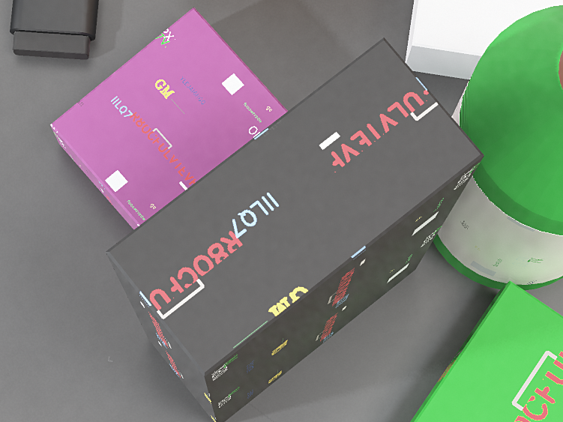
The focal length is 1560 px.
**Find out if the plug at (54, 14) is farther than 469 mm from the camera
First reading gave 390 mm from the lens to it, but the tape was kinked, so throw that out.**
yes

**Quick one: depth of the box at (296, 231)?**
about 412 mm

